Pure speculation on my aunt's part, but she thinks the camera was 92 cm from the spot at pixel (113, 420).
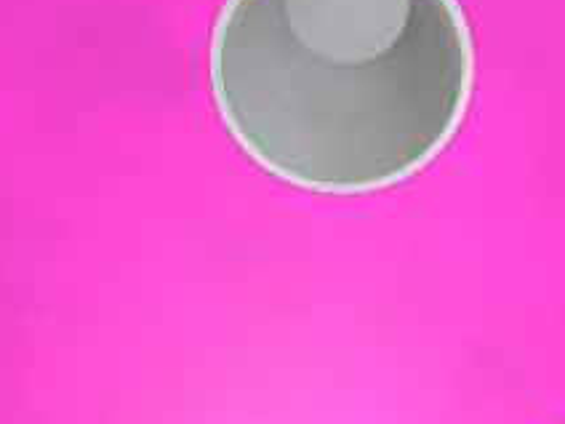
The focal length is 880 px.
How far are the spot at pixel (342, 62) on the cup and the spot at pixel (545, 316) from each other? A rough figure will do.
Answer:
14 cm
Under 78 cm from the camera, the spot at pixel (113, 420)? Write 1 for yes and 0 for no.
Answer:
1
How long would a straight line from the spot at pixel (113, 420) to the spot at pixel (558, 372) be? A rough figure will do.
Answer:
21 cm
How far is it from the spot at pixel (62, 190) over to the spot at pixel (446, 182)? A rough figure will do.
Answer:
16 cm
